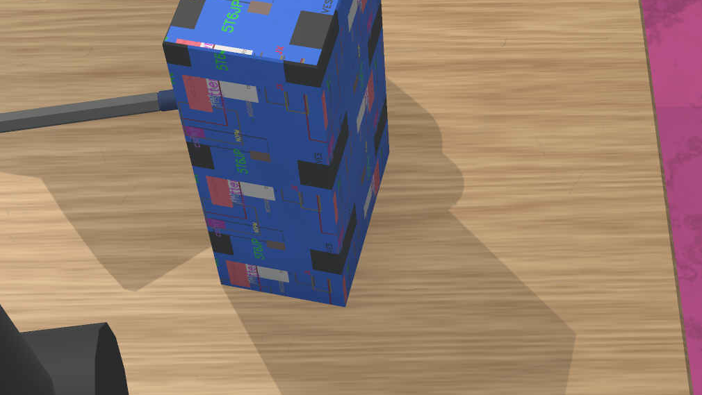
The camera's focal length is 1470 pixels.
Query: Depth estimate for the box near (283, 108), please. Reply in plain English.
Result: Looks like 0.548 m.
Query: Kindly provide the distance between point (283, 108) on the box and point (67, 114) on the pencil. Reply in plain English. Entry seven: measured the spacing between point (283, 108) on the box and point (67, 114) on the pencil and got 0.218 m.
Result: I get 0.218 m.
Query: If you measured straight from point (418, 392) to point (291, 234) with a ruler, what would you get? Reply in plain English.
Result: Straight line: 0.093 m.
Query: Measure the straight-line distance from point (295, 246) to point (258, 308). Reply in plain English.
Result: It comes to 0.052 m.
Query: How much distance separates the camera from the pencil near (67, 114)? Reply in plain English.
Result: That's 0.757 m.
